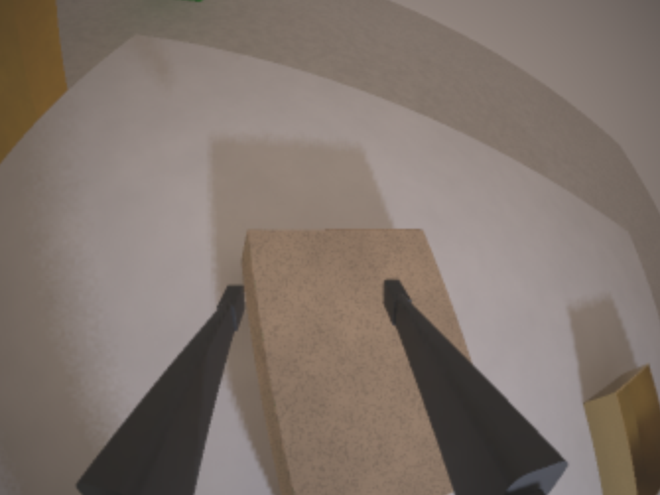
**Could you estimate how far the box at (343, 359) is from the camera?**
22.2 cm.

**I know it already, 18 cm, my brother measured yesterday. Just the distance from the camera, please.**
The stated value is 18 cm.

